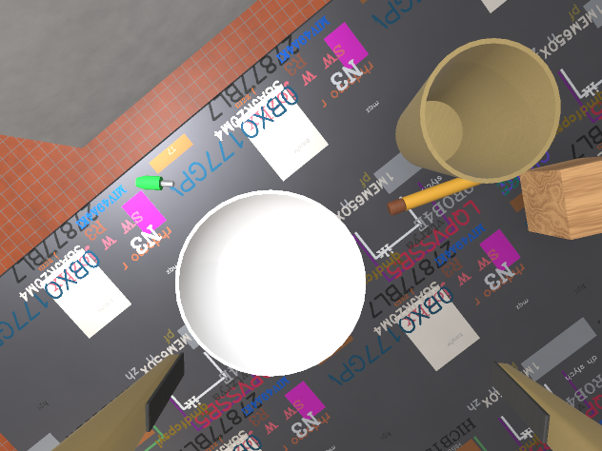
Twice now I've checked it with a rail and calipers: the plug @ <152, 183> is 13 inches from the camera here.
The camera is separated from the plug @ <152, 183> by 13 inches.
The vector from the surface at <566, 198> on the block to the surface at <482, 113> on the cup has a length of 3.5 inches.
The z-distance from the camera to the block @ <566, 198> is 11.7 inches.
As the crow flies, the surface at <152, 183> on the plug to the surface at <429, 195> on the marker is 9.2 inches.
